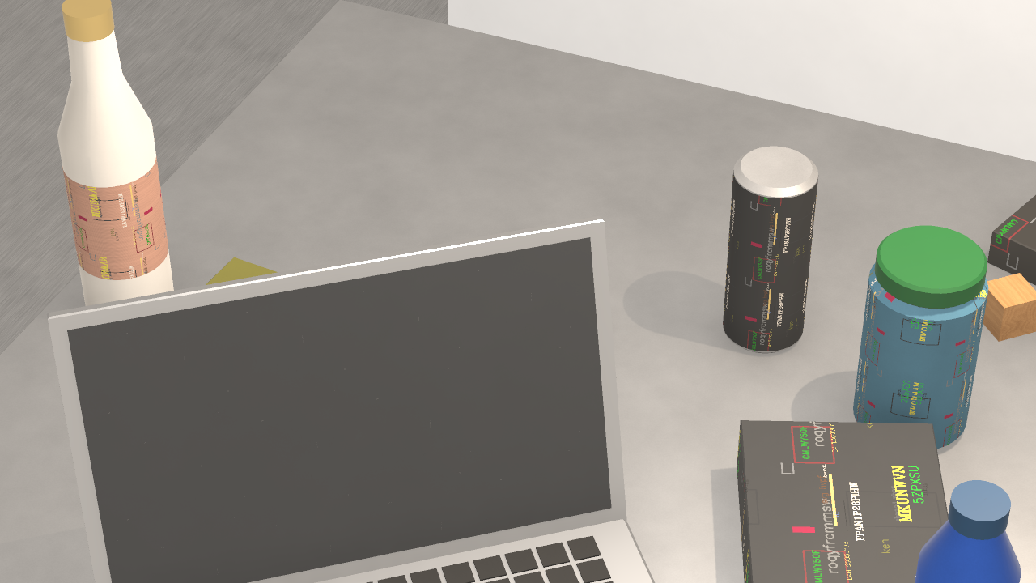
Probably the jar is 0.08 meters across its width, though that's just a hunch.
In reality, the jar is 0.07 meters wide.
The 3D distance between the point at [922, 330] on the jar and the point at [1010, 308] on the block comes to 0.16 meters.
